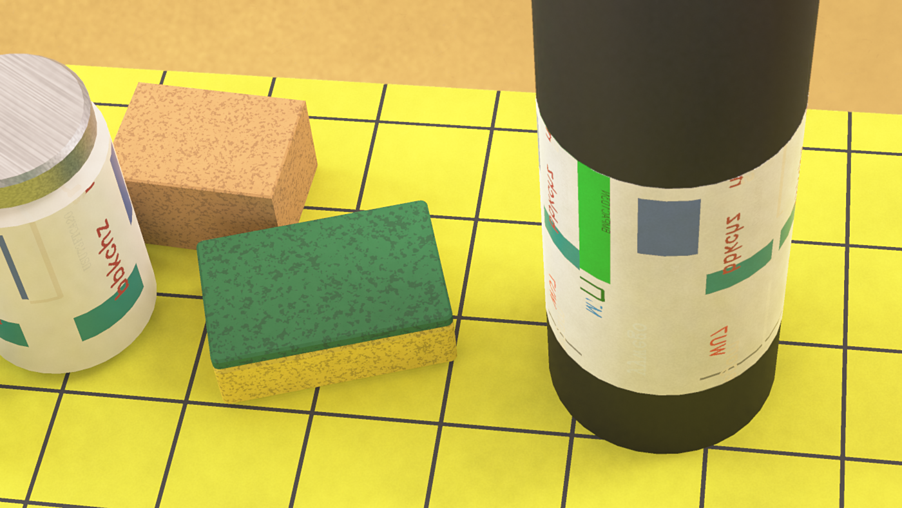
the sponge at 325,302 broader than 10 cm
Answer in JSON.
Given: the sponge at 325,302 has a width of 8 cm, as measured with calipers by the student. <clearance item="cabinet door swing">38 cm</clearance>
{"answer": false}
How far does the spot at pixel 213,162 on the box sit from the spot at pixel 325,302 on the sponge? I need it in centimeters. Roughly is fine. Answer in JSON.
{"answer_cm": 10}
